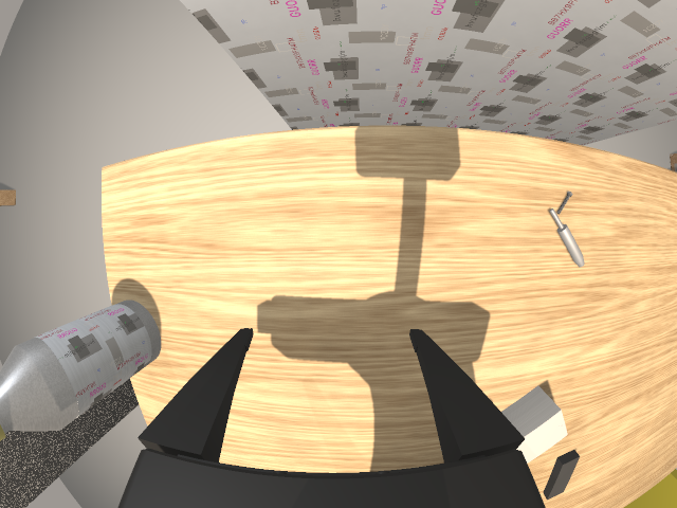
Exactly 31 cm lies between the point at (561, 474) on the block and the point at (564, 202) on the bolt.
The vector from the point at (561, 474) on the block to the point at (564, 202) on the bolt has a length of 31 cm.
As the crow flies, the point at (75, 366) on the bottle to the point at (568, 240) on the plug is 35.6 cm.
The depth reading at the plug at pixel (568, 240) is 17.1 cm.
